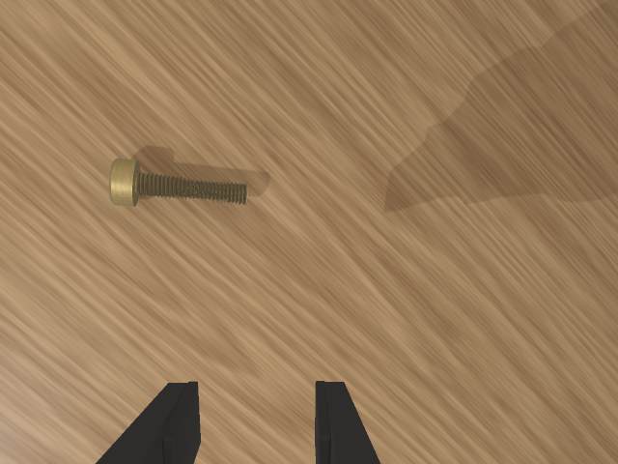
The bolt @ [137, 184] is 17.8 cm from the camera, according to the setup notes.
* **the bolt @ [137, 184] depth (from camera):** 17.8 cm.
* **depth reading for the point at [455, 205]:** 23.5 cm.
